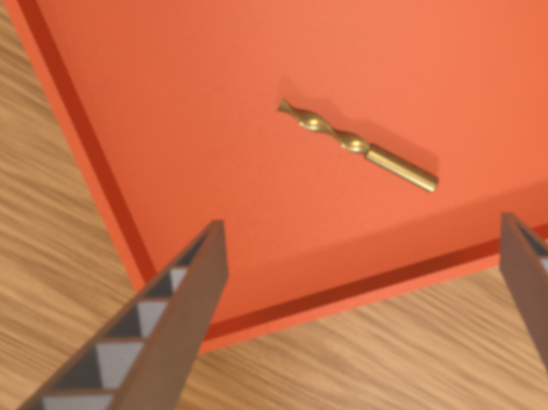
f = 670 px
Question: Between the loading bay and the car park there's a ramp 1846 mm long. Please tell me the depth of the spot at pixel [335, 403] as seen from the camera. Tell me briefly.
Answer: Relative to the camera, the spot at pixel [335, 403] sits at a depth of 362 mm.

